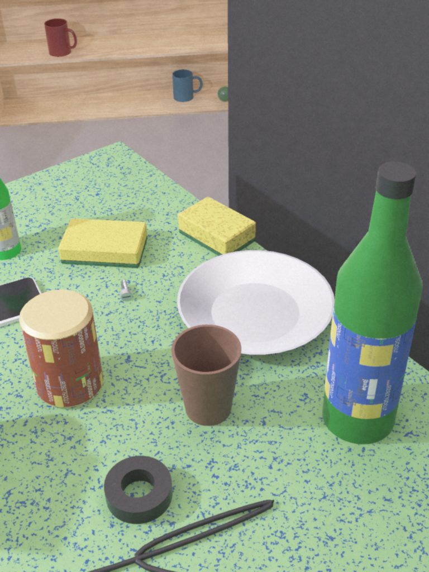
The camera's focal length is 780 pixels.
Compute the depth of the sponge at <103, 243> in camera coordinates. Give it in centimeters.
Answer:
about 101.3 cm
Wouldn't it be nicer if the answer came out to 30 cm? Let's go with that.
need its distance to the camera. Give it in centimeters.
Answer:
about 101.3 cm
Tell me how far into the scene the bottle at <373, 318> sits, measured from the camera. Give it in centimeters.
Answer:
about 68.1 cm
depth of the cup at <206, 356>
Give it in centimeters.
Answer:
about 82 cm
